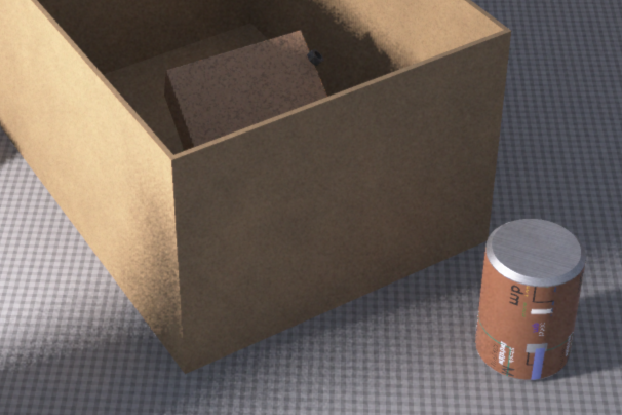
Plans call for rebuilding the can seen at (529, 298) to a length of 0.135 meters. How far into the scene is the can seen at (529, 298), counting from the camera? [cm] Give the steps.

Actual size: about 12.6 cm
Opposite edges: (521, 379), (539, 219)
Apparent size = sqrt((539 - 521)^2 + (379 - 219)^2) = 161 px
Focal length: about 1470 px
Distance = focal length * actual size / apparent size = 1470 * 12.6 / 161 = 115.0 cm
